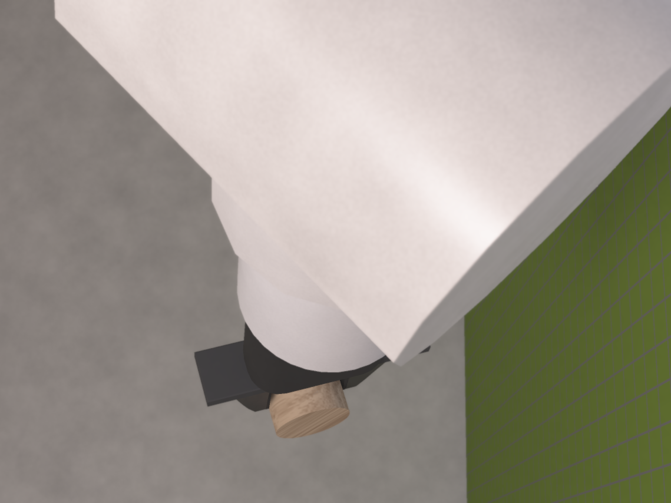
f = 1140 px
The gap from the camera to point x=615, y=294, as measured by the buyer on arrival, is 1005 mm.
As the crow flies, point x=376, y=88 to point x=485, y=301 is 1496 mm.
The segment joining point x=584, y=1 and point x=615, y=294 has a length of 764 mm.
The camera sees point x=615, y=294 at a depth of 1005 mm.
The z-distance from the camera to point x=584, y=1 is 271 mm.
